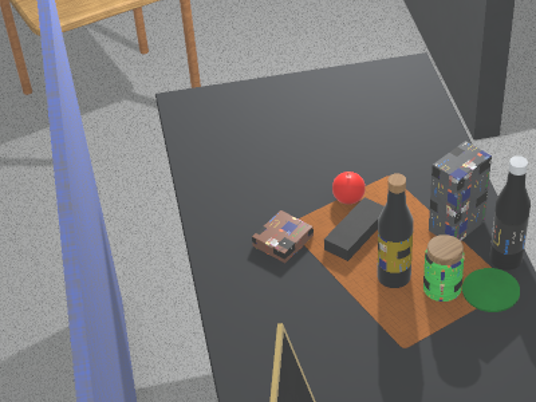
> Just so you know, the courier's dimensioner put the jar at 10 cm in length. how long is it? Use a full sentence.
The longest visible dimension of the jar is 10 cm.
